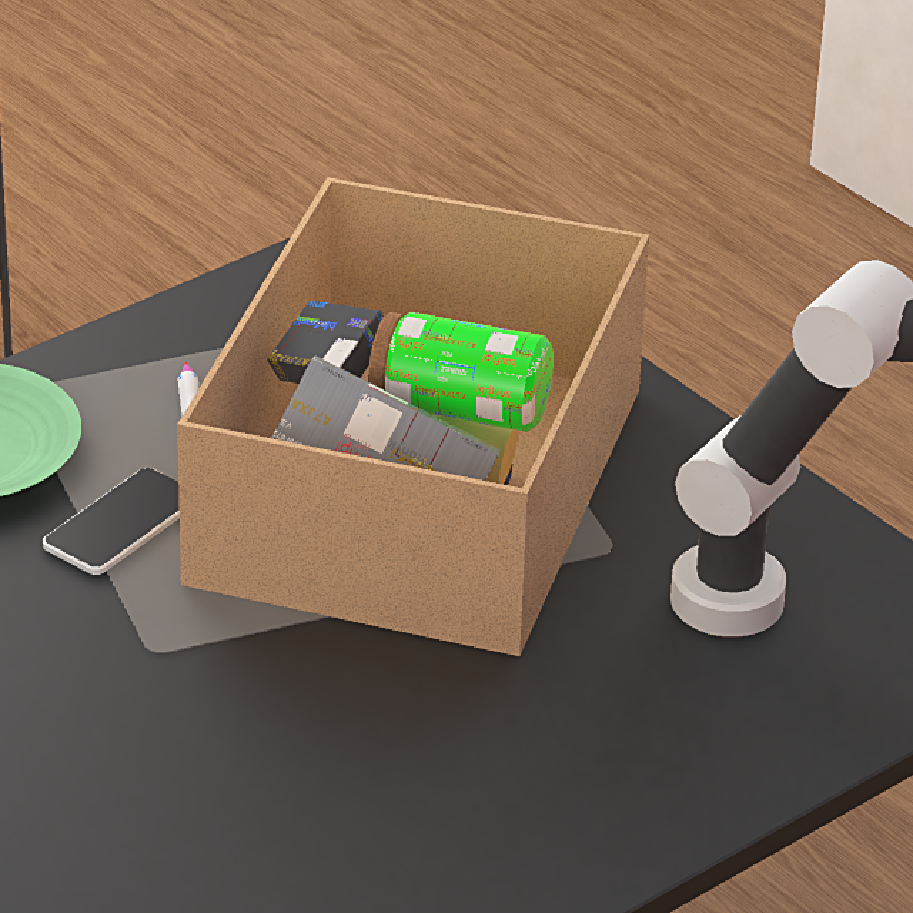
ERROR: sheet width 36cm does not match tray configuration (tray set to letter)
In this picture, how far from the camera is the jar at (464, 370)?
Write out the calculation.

Physical span ≈ 15.5 cm
Endpoints: (370, 353), (550, 386)
Span in pixels = √((550 - 370)² + (386 - 353)²) = 183 px
Focal length ≈ 3830 px
Depth = focal length × physical span / span in pixels = 3830 × 15.5 / 183 = 324.4 cm
